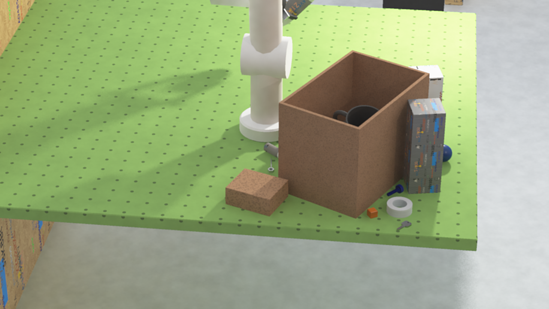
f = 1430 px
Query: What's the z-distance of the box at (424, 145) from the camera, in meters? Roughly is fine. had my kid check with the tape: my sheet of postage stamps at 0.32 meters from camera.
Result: 3.1 meters.
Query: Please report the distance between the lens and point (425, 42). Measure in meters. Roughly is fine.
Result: 3.8 meters.
